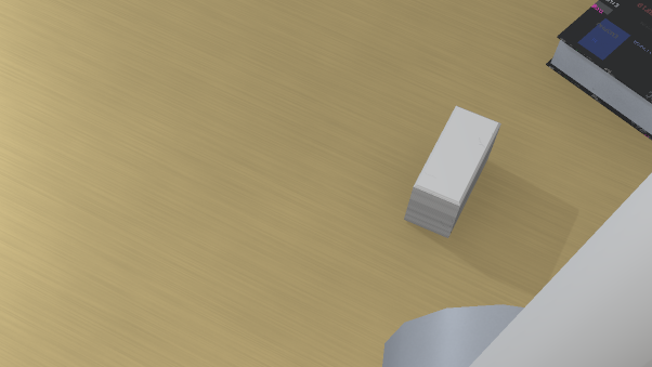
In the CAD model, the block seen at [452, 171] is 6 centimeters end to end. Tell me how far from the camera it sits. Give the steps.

Real size = 6.0 cm (given)
Edge pixels: (423, 226), (479, 115)
Size in the image = √((479 − 423)² + (226 − 115)²) = 124 px
Focal length ≈ 1130 px
Distance from the camera = focal length × real size ÷ size in the image = 1130 × 6.0 ÷ 124 = 54.7 cm
